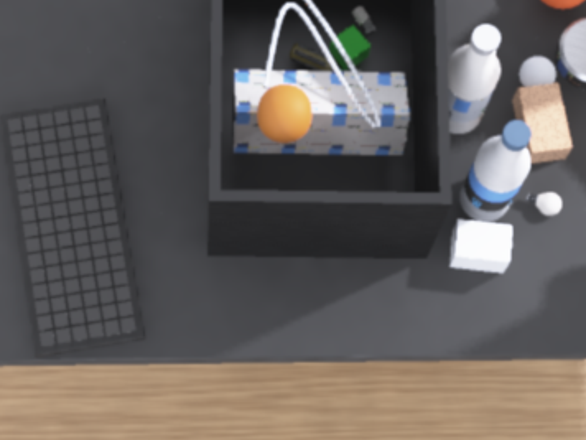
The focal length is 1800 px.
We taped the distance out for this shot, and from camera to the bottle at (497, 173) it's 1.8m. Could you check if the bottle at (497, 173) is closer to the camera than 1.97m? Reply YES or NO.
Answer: YES
